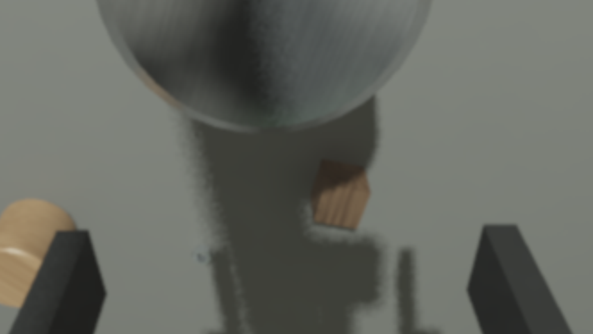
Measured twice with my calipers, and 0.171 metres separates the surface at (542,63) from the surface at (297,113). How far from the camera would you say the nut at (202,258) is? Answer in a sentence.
It's 0.303 metres away.

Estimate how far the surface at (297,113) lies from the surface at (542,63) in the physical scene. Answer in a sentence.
I'll go with the given 0.171 metres.

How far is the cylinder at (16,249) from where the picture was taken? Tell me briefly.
0.248 metres.

